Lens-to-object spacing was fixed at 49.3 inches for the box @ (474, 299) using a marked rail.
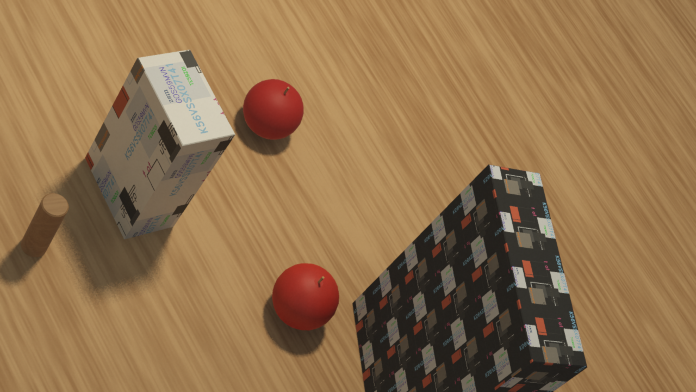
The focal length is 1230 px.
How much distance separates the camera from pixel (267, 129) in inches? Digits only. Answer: 60.3
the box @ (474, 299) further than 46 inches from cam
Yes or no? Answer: yes
